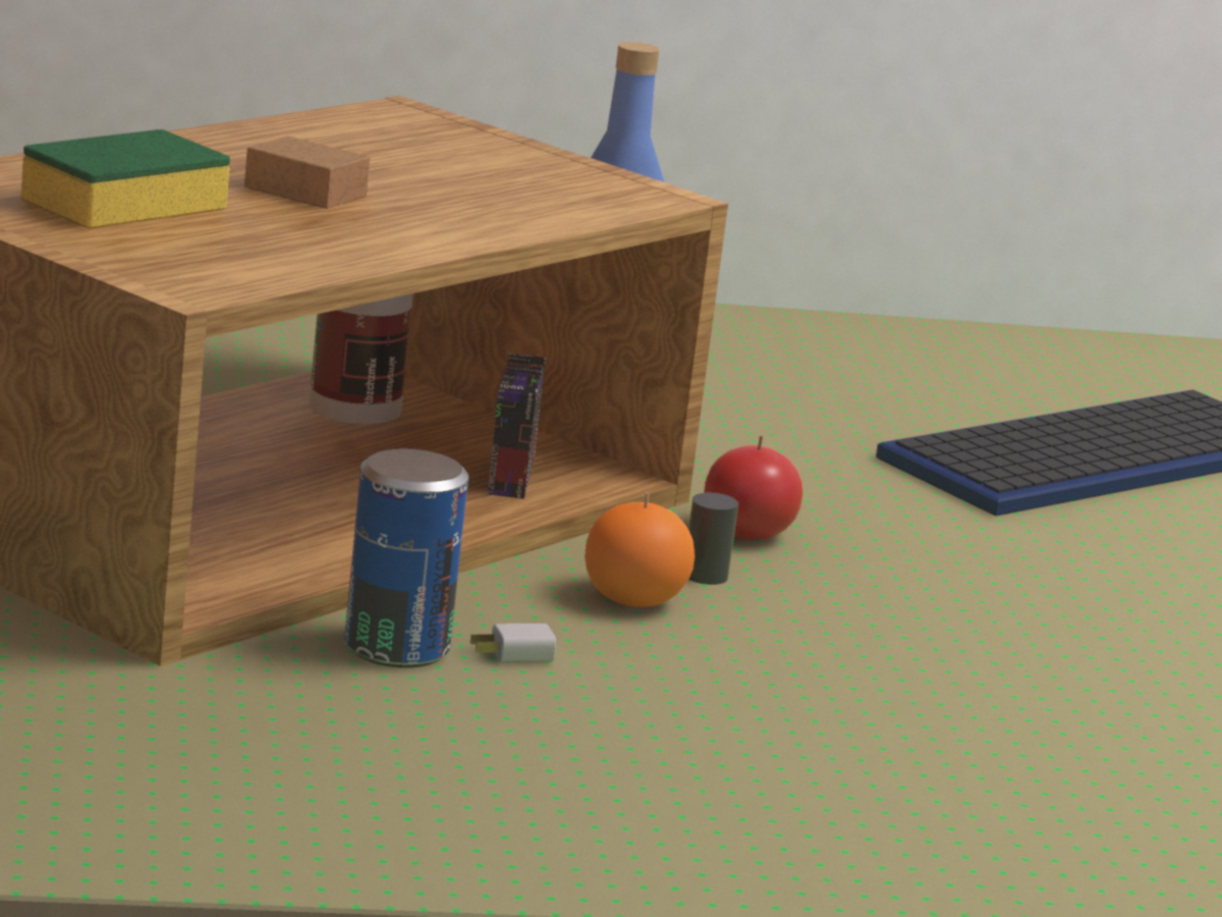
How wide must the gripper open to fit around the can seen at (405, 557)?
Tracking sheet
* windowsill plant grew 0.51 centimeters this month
7 centimeters.
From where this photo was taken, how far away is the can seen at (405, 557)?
198 centimeters.
